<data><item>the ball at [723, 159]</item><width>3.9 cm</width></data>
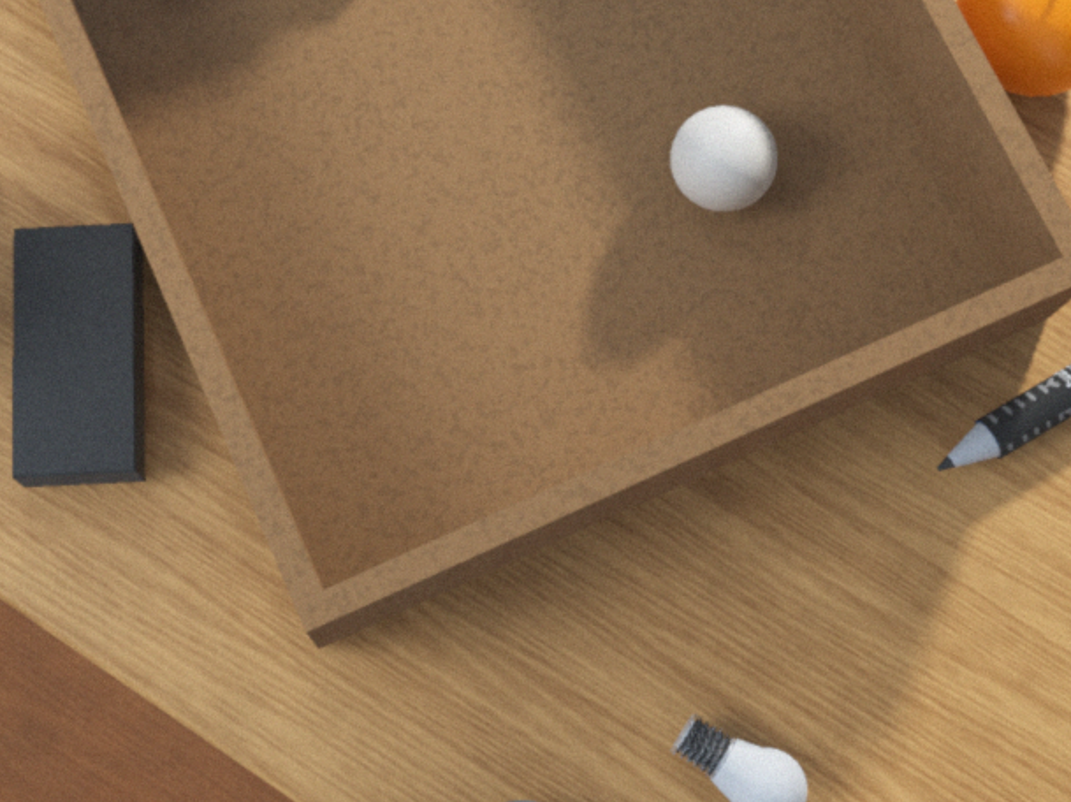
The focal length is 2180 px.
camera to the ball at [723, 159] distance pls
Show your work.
Real size = 3.9 cm (as stated)
Endpoints: (670, 158), (776, 158)
Size in pixels = 776 - 670 = 106 px
Distance = focal length × real size / size in pixels = 2180 × 3.9 / 106 = 80.2 cm
